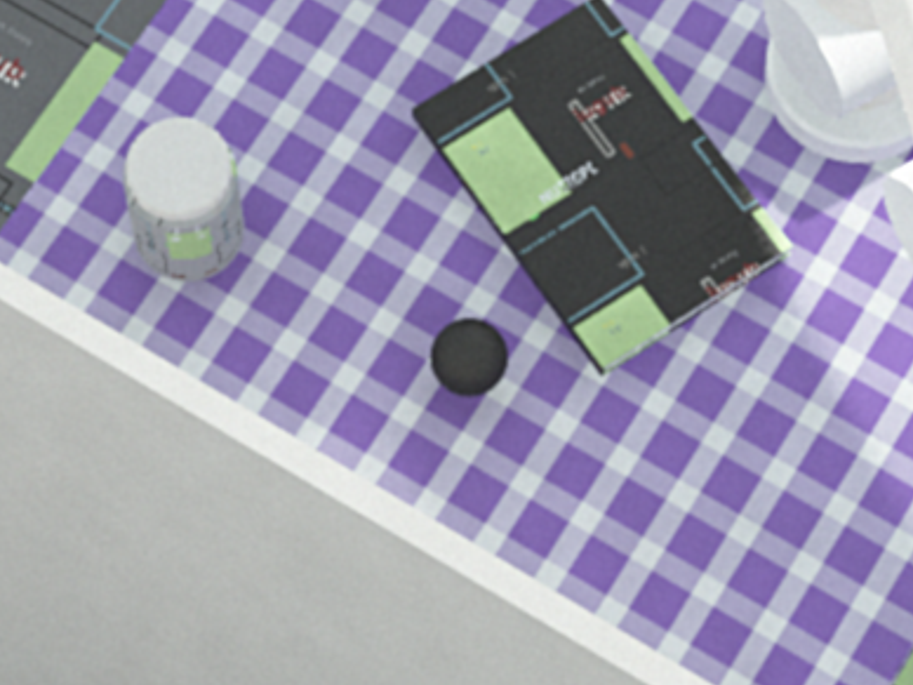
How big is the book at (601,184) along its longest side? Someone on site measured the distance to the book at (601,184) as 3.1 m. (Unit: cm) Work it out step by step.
Depth ≈ 310.0 cm (as stated)
Edges: (507, 51), (698, 314)
Span in the image = √((698 − 507)² + (314 − 51)²) = 325 px
Focal length ≈ 4140 px
Physical span = depth × span in the image ÷ focal length = 310.0 × 325 ÷ 4140 = 24.3 cm
